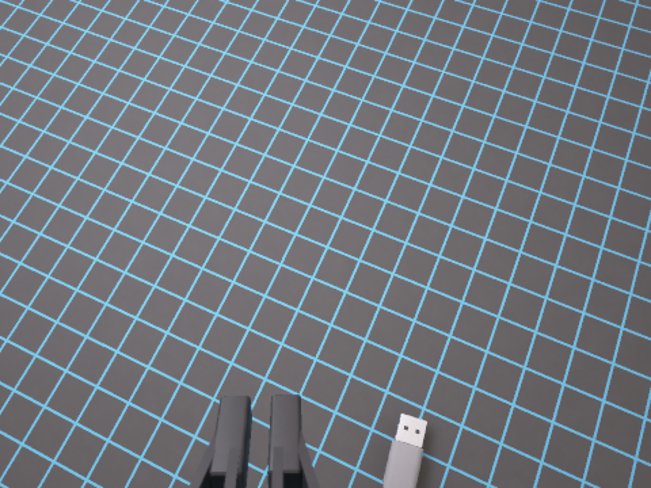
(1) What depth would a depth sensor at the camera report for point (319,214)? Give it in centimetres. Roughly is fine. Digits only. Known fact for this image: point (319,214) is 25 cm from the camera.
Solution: 25
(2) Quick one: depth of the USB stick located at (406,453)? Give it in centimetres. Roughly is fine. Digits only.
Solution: 20
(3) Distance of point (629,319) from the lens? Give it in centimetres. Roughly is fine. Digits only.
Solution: 23
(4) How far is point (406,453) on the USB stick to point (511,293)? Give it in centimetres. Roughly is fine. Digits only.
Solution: 9
